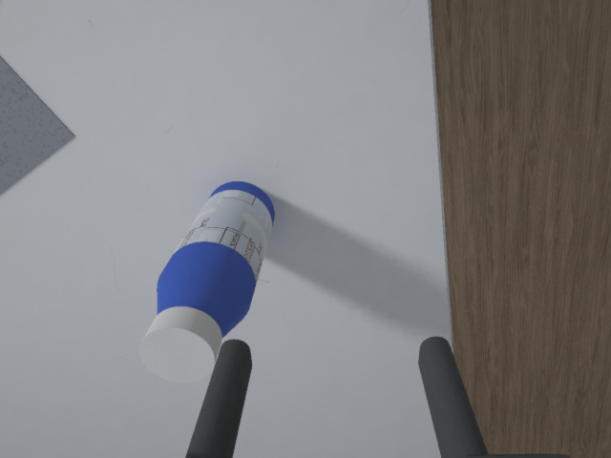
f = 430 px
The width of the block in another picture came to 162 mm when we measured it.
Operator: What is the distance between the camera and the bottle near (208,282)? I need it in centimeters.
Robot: about 19.4 centimetres
